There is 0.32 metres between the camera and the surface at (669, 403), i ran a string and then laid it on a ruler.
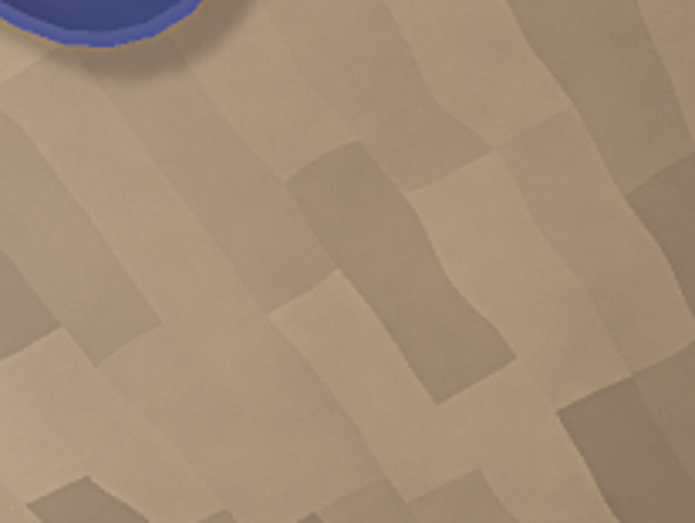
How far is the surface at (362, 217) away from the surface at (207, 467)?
0.092 metres
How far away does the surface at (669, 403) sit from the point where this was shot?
0.32 metres
